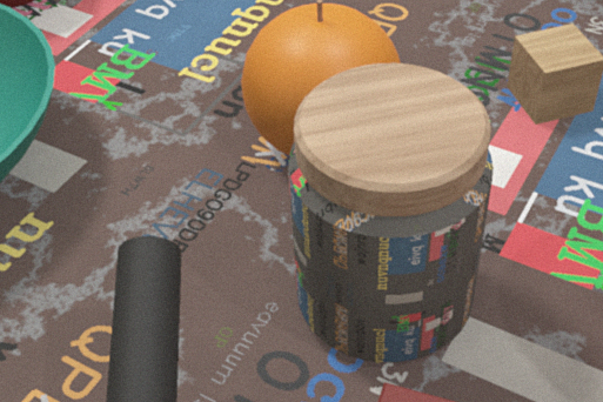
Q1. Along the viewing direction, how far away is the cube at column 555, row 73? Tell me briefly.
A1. Estimated at 419 millimetres.

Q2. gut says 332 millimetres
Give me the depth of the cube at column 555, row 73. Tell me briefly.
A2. It's about 419 millimetres away.

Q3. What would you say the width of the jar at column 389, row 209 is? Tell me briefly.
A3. Somewhere near 67 millimetres.

